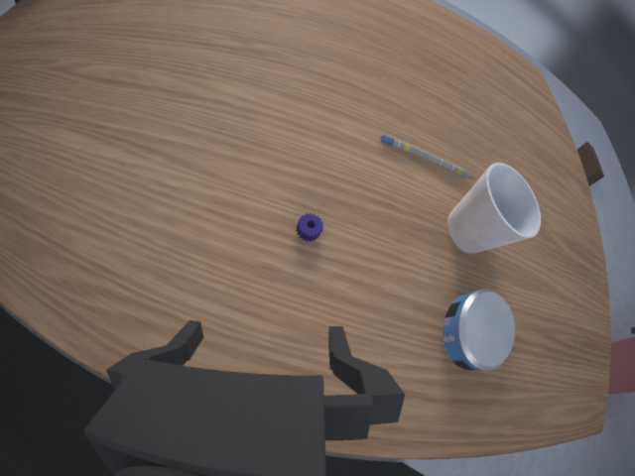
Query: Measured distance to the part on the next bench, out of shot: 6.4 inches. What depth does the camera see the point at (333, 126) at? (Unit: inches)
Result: 13.2 inches
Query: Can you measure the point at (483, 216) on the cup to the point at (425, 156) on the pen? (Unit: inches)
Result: 4.9 inches
